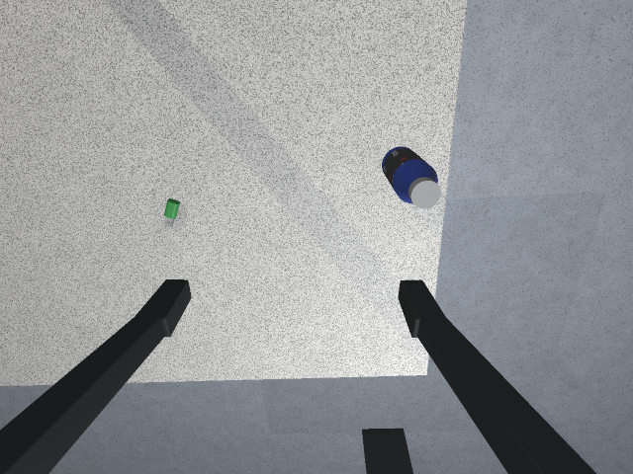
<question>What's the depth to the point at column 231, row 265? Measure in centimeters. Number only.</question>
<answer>53.9</answer>
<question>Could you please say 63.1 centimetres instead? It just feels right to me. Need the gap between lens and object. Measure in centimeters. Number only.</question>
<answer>53.9</answer>
